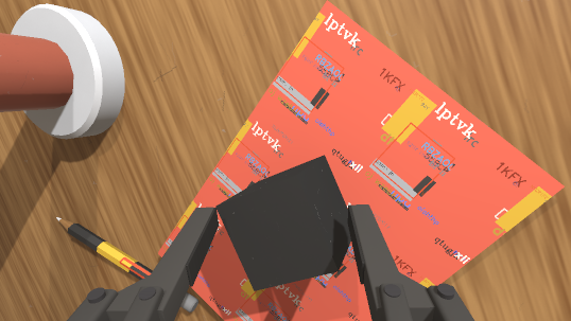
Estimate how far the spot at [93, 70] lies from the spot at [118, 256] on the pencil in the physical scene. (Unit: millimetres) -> A string stretched from the spot at [118, 256] on the pencil to the spot at [93, 70] would measure 141 mm.
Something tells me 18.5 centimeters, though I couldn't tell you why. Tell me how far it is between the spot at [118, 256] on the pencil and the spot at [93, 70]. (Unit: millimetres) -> Between the spot at [118, 256] on the pencil and the spot at [93, 70], the distance is 141 mm.
